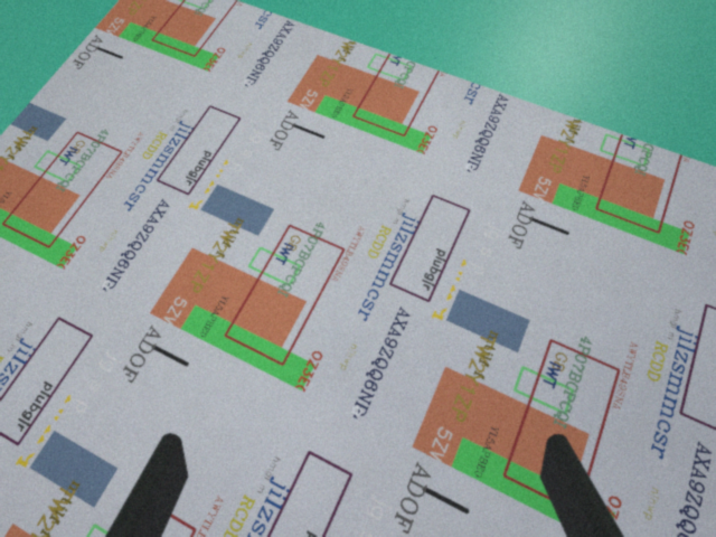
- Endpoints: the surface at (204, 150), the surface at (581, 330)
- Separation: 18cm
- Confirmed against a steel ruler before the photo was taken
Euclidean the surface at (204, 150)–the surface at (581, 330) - 18cm
